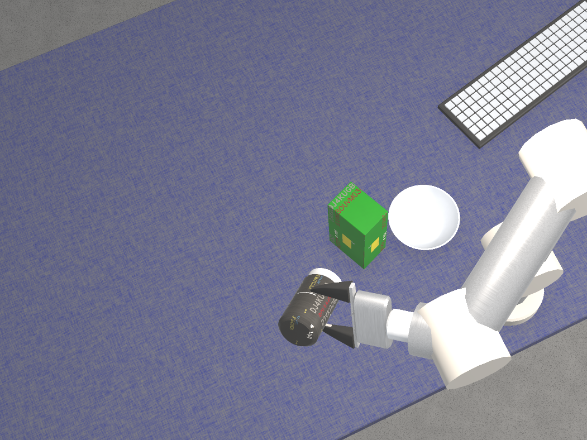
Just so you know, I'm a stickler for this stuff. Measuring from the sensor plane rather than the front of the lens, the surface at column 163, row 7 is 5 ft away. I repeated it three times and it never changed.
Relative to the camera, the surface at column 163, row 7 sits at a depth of 5 ft.
